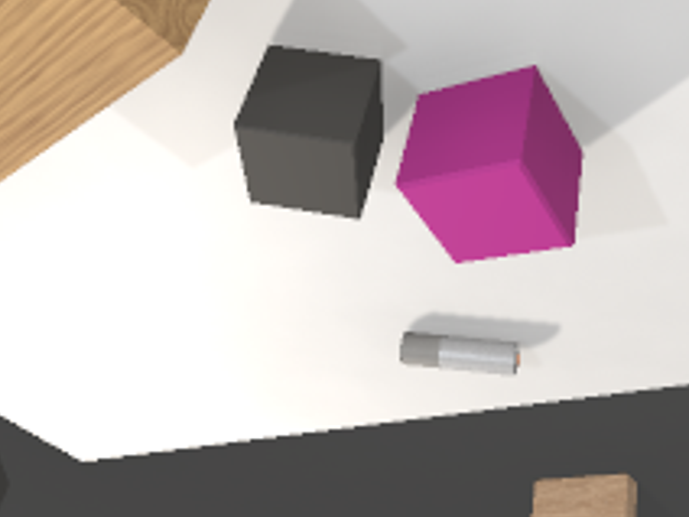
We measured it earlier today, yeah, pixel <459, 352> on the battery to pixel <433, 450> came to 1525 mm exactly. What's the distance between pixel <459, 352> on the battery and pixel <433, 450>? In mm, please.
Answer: 1525 mm
